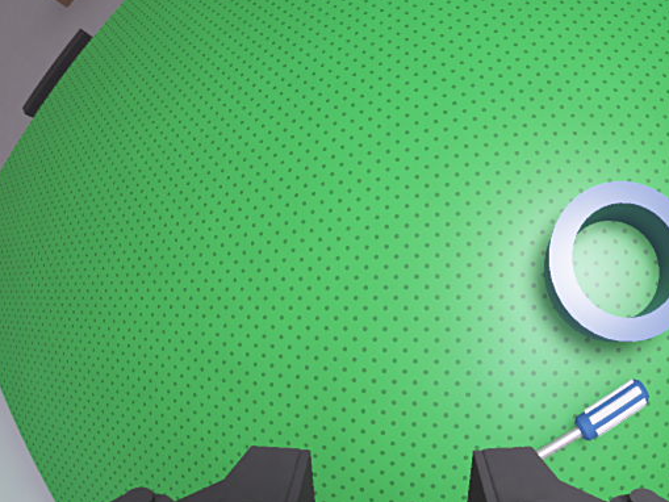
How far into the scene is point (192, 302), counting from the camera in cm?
42.9 centimeters.
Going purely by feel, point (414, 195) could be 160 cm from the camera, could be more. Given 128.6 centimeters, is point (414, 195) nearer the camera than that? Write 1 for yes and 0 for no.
1
